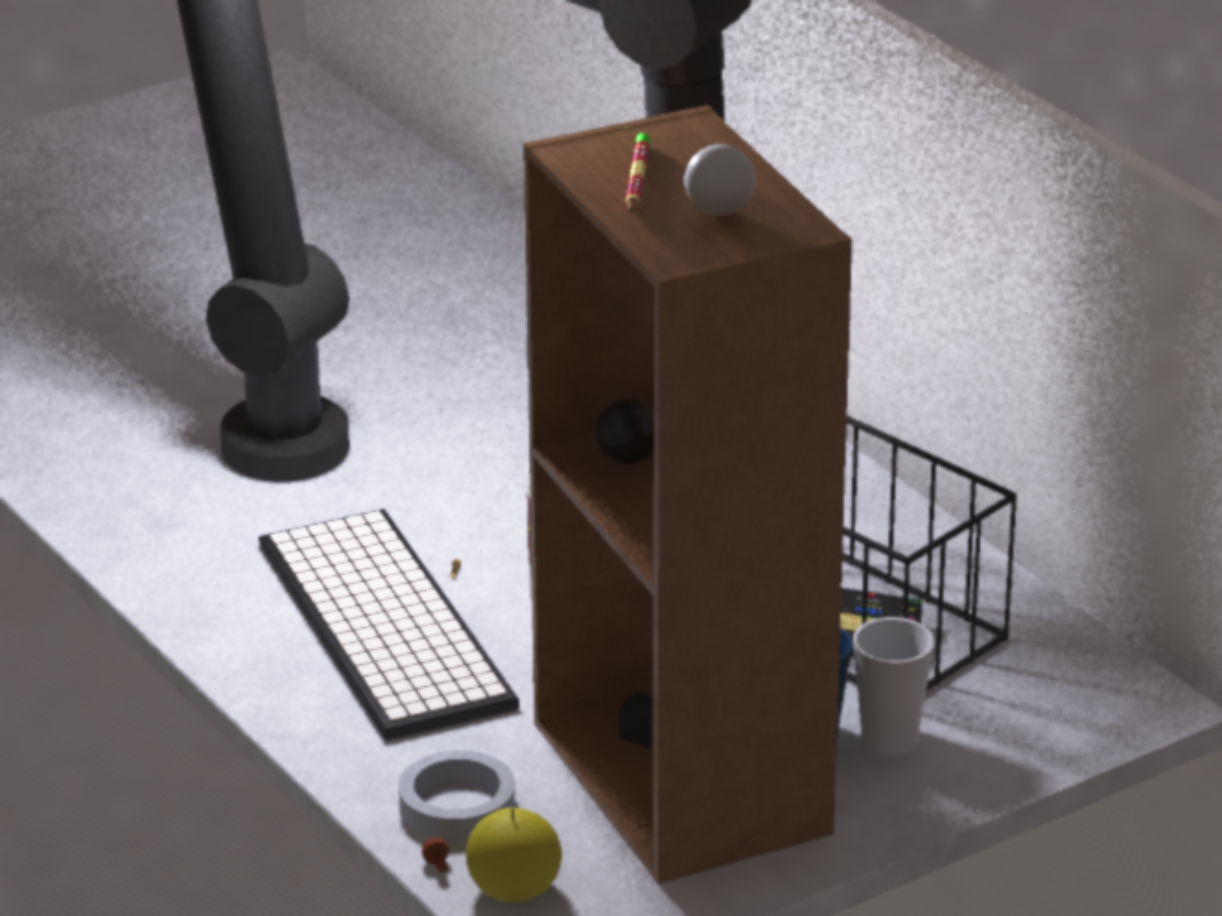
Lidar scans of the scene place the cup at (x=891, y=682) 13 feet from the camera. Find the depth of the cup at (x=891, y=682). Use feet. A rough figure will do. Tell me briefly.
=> According to the information above, 13 feet.
